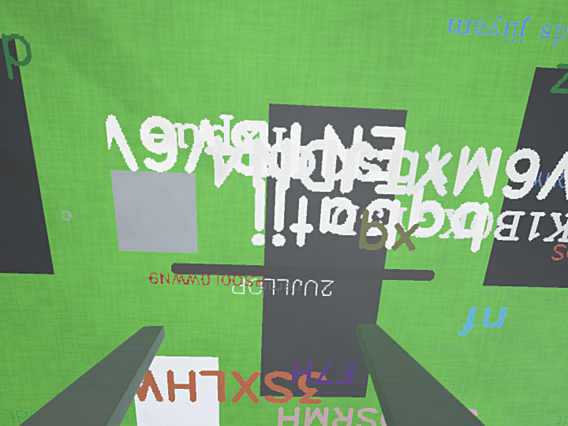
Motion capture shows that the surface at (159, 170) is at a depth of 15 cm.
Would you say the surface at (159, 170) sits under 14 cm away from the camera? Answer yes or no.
No
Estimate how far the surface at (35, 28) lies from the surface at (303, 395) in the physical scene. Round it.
I get 20 cm.
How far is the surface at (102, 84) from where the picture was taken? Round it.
It's 14 cm away.
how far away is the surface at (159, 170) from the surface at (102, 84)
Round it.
Straight line: 4 cm.
